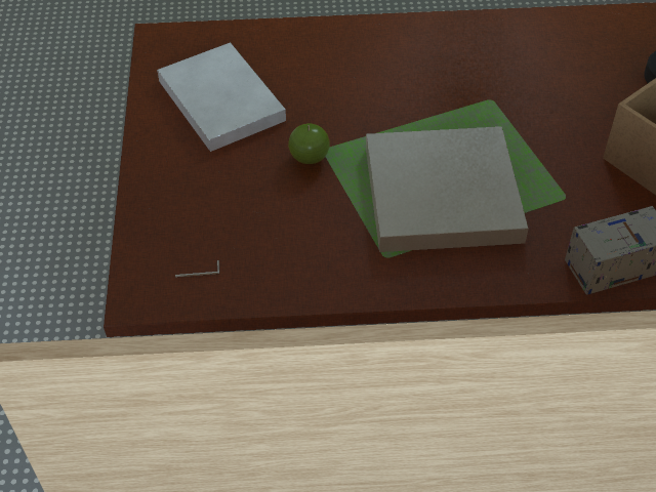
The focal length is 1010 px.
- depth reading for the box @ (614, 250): 1435 mm.
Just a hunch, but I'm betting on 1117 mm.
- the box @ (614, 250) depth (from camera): 1435 mm.
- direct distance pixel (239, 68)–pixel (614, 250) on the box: 725 mm.
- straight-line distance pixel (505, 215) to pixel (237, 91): 516 mm.
